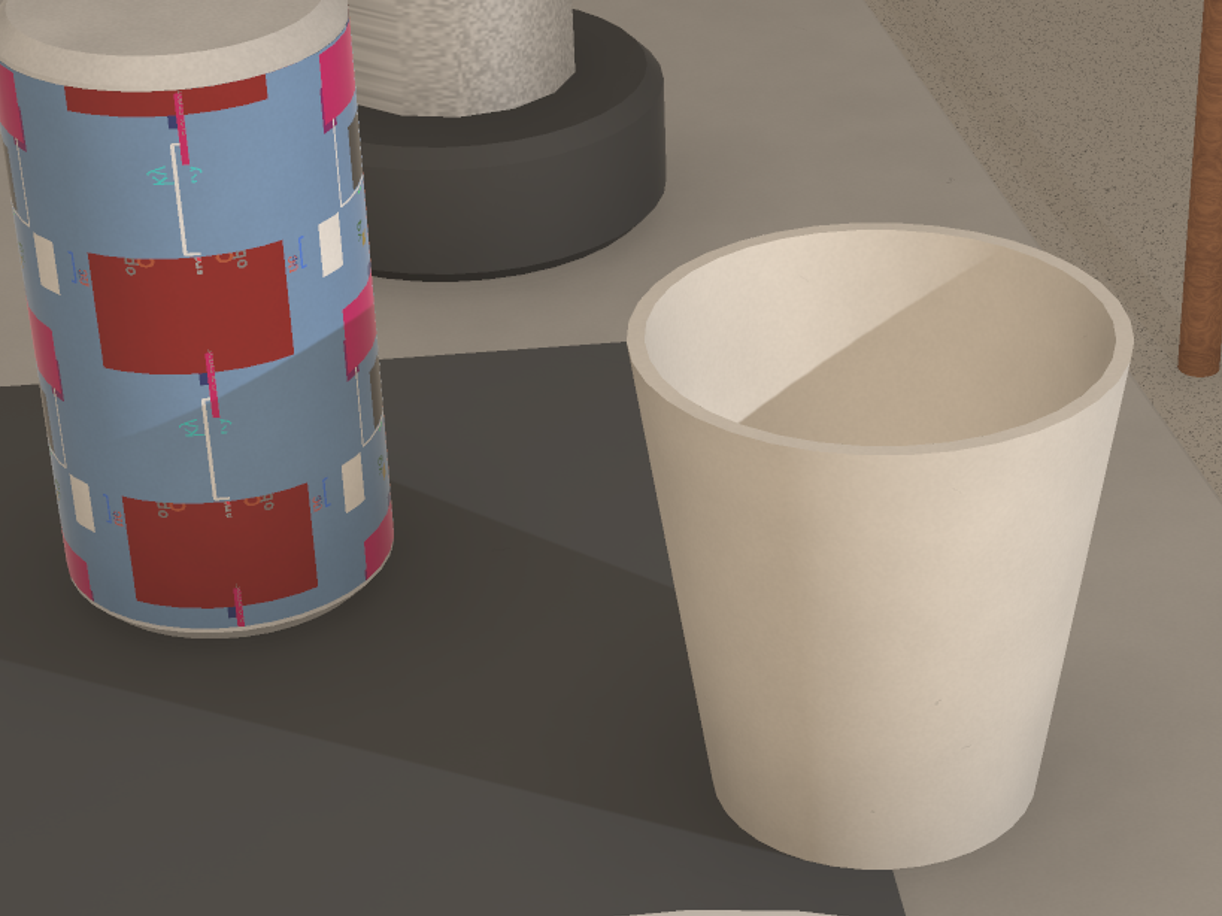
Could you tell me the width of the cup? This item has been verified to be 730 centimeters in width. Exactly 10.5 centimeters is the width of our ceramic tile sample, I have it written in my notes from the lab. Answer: Roughly 7.3 centimeters. The 730 centimeters figure must have the wrong number or unit.
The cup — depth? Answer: approx. 49.7 centimeters
